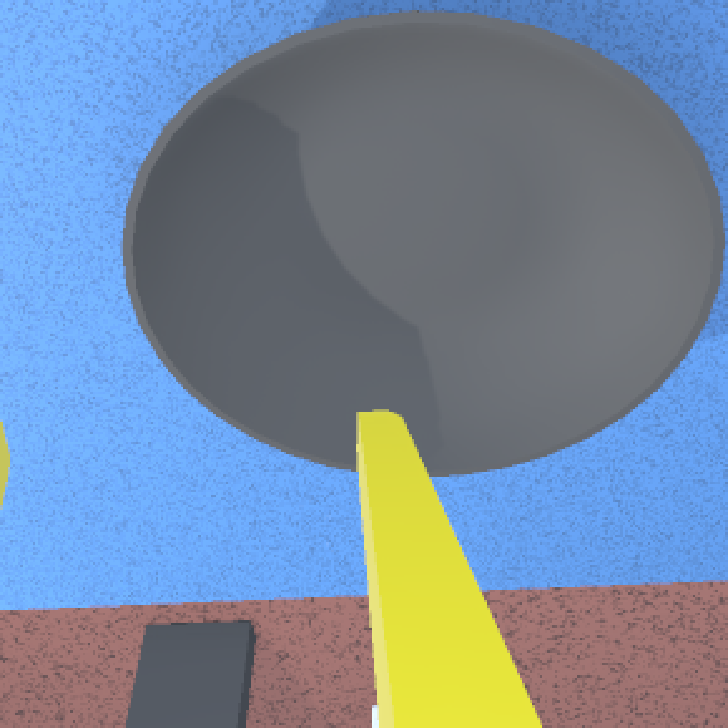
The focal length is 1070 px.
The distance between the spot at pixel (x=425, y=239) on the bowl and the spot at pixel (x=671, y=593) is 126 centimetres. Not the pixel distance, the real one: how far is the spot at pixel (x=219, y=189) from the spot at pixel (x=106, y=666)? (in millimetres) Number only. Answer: 1477
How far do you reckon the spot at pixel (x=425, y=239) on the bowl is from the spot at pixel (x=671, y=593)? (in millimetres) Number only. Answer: 1260
